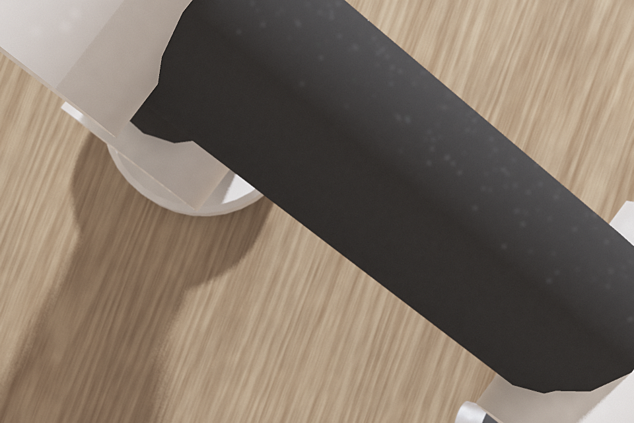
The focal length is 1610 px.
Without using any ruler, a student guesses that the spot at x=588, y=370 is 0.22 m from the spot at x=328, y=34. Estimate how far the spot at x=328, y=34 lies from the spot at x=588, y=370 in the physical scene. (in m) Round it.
0.16 m
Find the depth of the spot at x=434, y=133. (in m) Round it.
0.56 m
